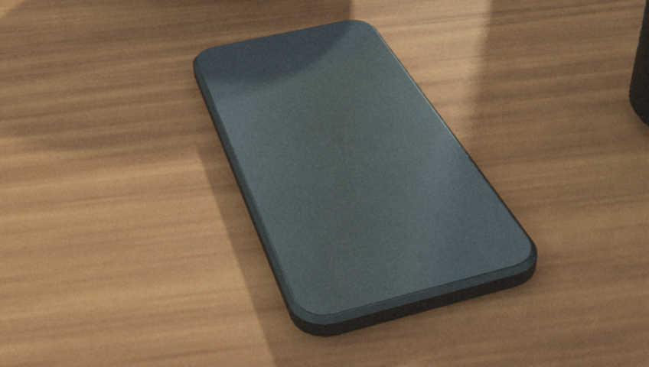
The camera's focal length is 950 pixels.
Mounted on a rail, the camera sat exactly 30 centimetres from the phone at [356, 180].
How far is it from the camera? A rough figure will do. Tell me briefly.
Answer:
Based on your figure, 30 centimetres.
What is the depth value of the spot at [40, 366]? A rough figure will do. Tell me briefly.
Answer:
26 centimetres.
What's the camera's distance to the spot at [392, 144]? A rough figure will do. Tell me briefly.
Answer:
31 centimetres.
